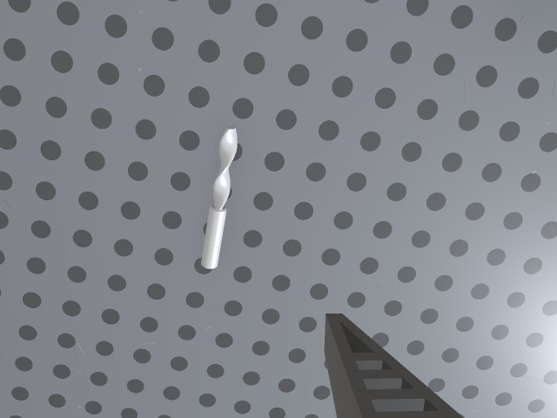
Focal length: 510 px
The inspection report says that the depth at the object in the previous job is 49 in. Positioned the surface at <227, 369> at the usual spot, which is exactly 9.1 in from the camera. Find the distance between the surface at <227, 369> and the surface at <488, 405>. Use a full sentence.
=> Going straight from the surface at <227, 369> to the surface at <488, 405> covers 4.9 in.
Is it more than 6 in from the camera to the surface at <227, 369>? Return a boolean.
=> True
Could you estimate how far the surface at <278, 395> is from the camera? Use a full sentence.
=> The z-distance from the camera to the surface at <278, 395> is 9.4 in.
